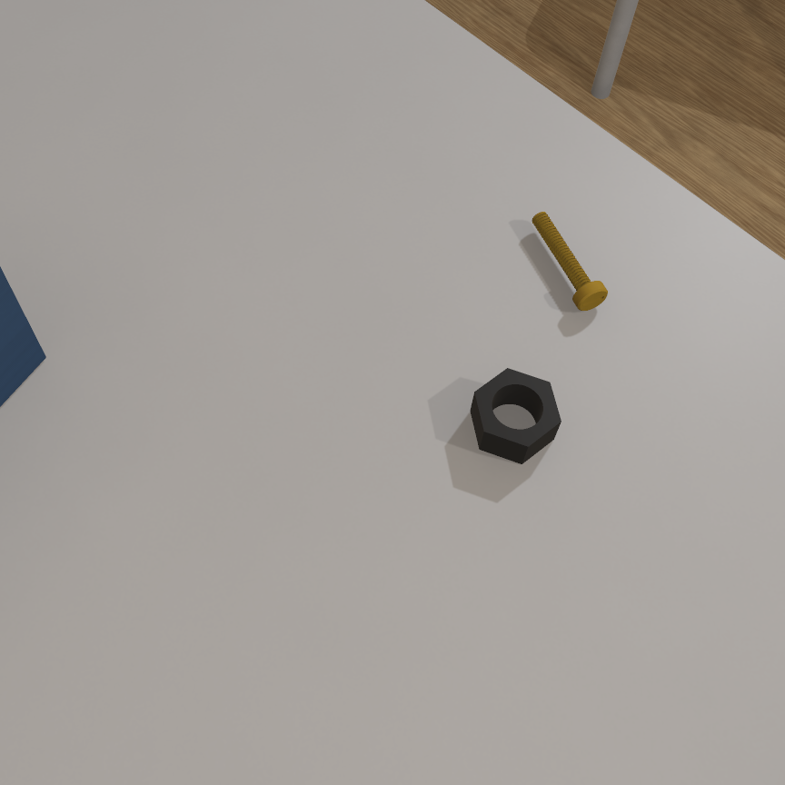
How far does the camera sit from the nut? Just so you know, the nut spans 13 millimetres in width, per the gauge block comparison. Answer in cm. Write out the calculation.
True size ≈ 1.3 cm (given)
Edge pixels: (473, 402), (557, 430)
Apparent size = √((557 - 473)² + (430 - 402)²) = 89 px
Focal length ≈ 970 px
Depth = focal length × true size / apparent size = 970 × 1.3 / 89 = 14.2 cm
